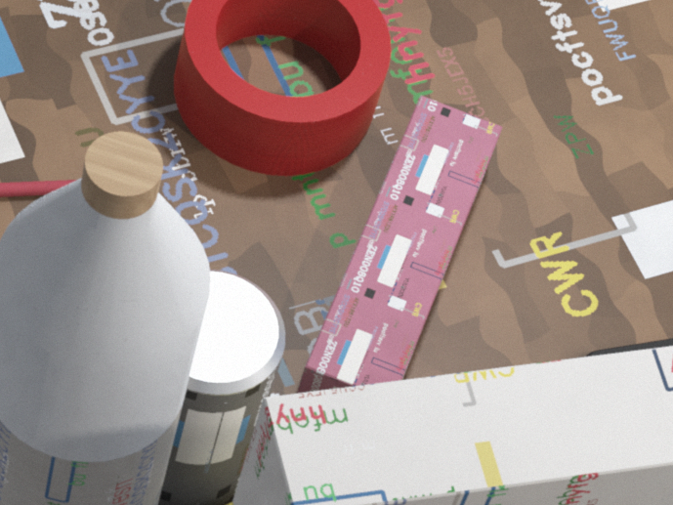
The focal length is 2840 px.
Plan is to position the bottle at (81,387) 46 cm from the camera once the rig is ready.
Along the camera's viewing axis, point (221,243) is 144.6 cm out.
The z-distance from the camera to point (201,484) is 132.9 cm.
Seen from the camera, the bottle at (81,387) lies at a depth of 113.6 cm.
